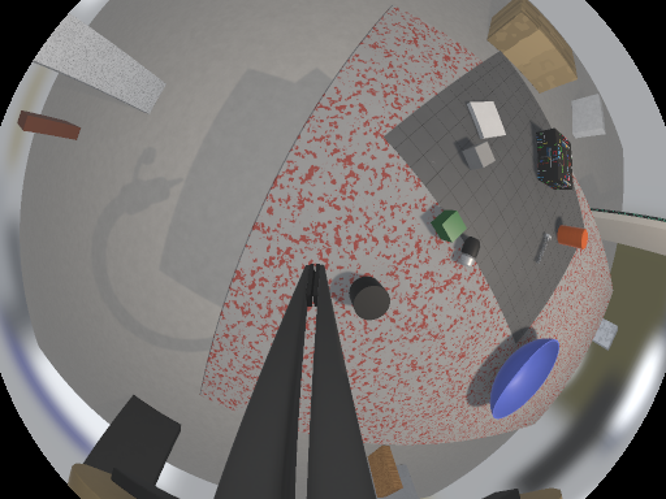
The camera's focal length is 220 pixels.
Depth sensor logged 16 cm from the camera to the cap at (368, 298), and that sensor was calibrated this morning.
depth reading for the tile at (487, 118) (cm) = 15.7
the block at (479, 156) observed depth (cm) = 15
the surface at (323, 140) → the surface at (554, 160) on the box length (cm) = 26.6
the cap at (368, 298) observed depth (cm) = 16
